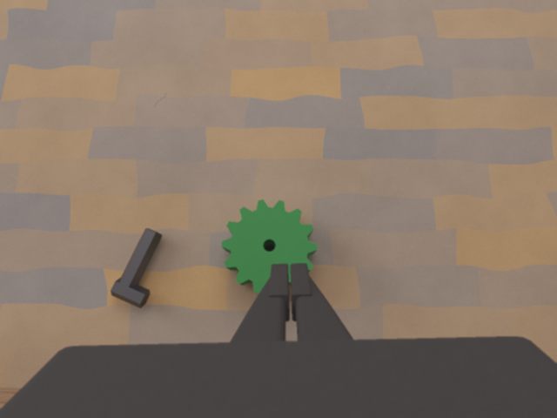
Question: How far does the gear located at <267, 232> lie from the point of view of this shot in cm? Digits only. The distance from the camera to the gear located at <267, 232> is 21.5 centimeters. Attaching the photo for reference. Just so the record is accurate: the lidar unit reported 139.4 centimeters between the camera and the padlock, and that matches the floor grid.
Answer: 21.5

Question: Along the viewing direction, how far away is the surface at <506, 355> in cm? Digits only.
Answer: 6.4

